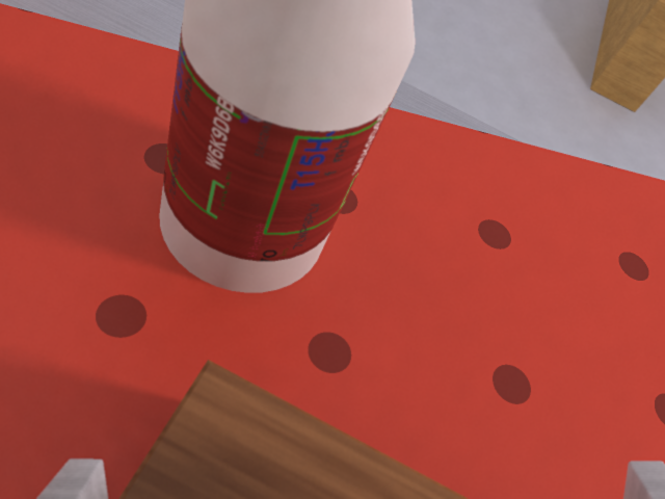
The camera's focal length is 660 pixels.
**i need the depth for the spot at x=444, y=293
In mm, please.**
190 millimeters.

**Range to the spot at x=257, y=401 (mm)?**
130 millimeters.

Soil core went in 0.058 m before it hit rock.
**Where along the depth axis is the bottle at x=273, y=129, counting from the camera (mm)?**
125 millimeters.

